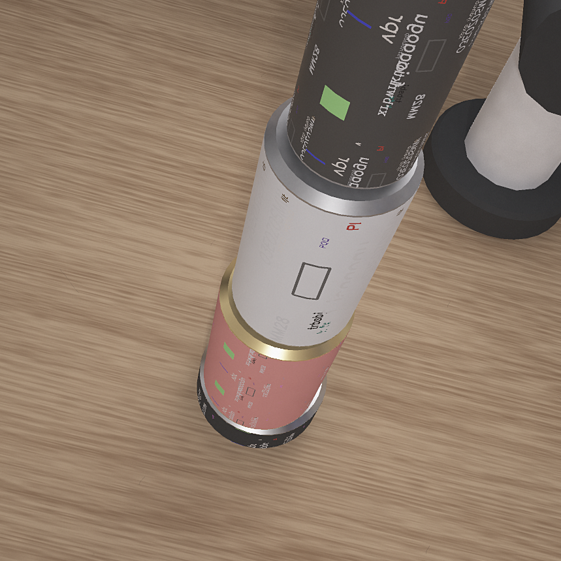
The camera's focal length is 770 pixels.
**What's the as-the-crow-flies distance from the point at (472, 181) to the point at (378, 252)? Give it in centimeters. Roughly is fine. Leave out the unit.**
32

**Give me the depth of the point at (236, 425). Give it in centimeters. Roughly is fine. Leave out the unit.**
48

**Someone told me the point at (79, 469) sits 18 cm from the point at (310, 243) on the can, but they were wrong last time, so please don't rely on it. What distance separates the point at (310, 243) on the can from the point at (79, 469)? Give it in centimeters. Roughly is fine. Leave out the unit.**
26

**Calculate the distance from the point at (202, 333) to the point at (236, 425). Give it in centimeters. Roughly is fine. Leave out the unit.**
9

